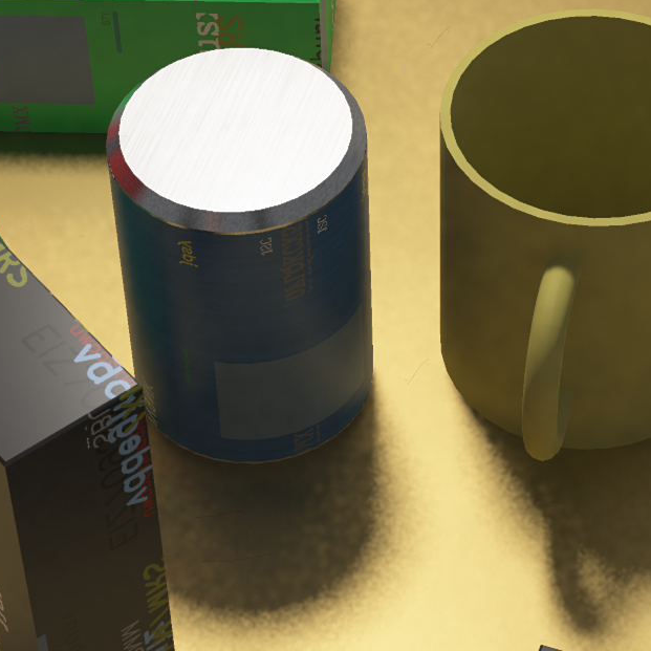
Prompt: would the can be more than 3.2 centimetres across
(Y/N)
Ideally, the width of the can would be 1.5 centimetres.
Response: Y

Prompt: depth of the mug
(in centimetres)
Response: Around 79.4 centimetres

